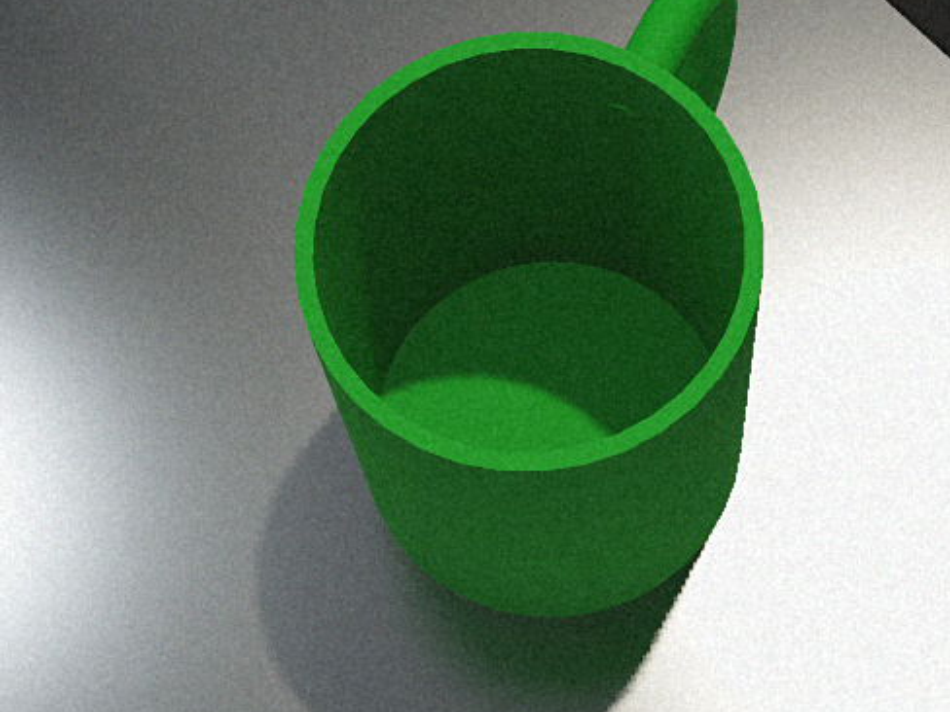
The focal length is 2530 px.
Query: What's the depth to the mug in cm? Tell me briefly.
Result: 49.6 centimetres.
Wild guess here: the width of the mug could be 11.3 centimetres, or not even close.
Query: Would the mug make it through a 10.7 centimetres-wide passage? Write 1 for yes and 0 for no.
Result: 1
